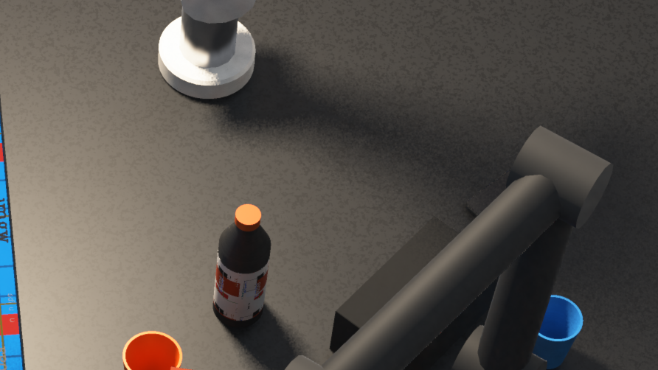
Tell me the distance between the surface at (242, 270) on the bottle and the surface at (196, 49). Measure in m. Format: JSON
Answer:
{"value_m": 0.39}
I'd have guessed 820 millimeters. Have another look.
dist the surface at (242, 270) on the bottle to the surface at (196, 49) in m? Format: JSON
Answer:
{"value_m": 0.39}
